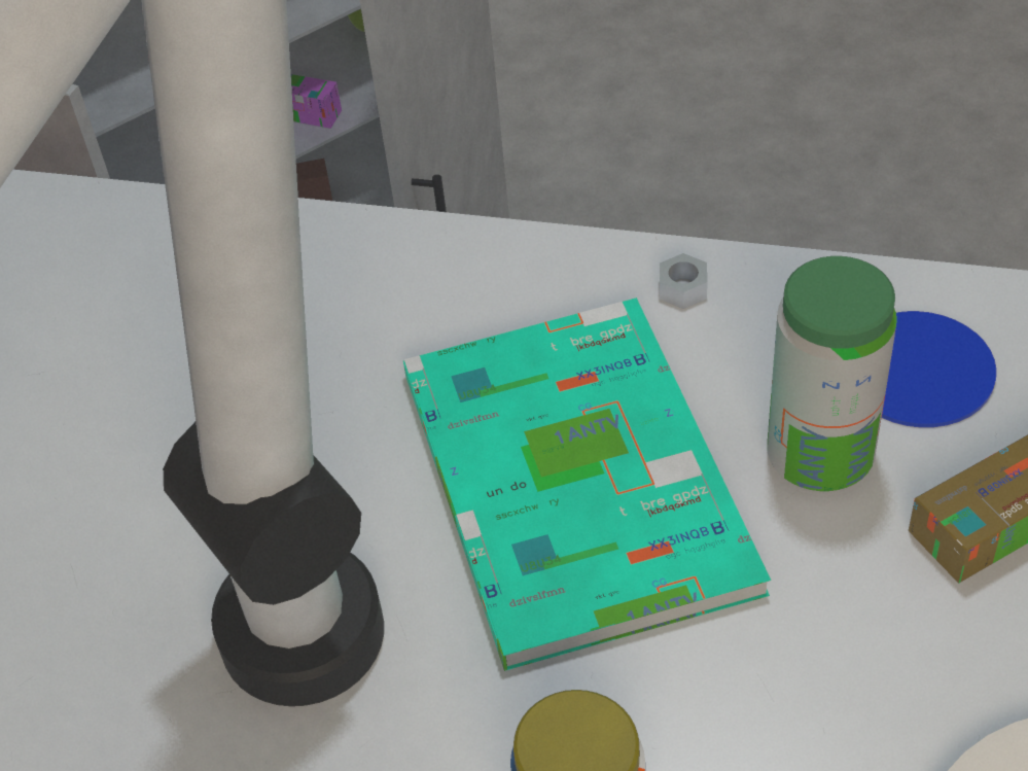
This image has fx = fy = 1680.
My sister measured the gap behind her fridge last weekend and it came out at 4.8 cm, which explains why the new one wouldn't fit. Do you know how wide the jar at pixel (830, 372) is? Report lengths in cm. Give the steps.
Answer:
Distance ≈ 96.8 cm
Endpoints: (773, 364), (886, 382)
Span in pixels = √((886 − 773)² + (382 − 364)²) = 114 px
Physical span = distance × span in pixels / focal length = 96.8 × 114 / 1680 = 6.6 cm
